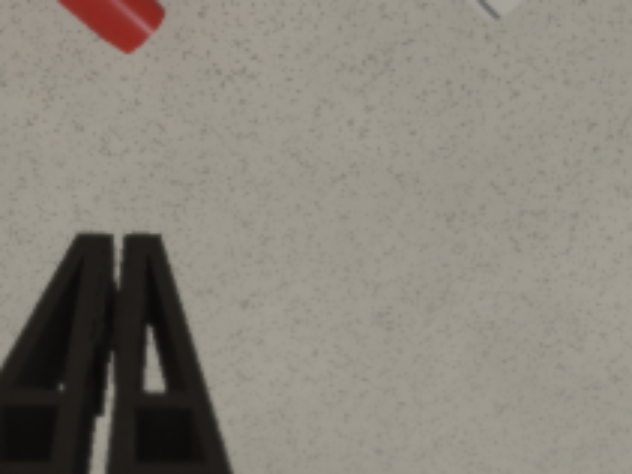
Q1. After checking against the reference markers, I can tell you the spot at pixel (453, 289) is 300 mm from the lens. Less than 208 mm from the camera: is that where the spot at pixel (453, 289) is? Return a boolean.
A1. false

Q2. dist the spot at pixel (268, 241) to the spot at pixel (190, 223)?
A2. 20 mm

